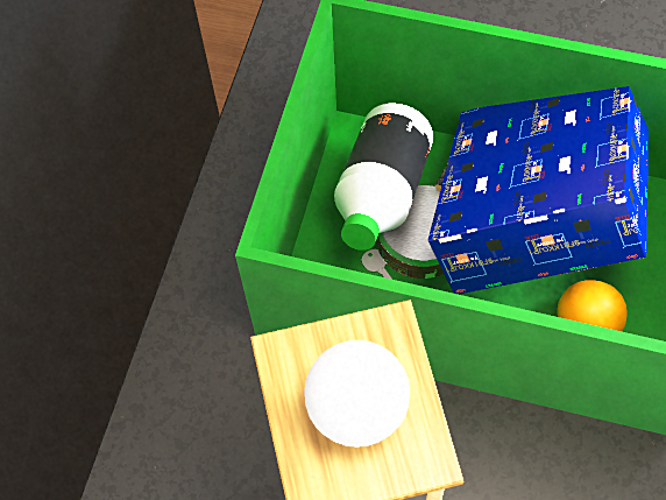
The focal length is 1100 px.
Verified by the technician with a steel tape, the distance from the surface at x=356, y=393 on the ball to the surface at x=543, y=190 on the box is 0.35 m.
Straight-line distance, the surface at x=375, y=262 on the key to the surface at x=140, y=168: 0.58 m.
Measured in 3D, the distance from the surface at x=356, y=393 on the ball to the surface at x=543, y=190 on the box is 0.35 m.
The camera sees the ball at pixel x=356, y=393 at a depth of 0.58 m.
